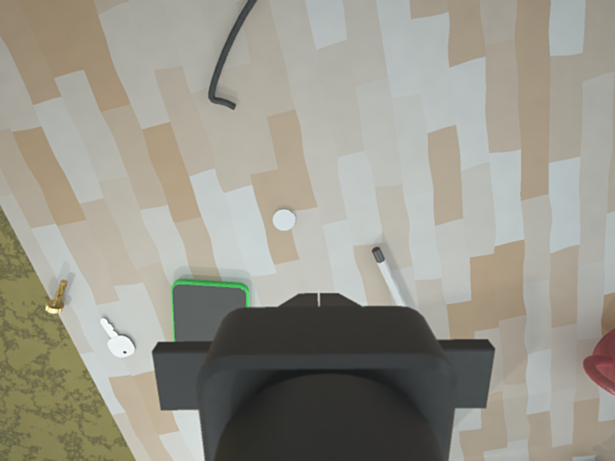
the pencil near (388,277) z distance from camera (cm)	34.2
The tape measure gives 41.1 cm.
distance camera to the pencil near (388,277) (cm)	41.1
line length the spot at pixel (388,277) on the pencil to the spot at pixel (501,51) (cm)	24.1
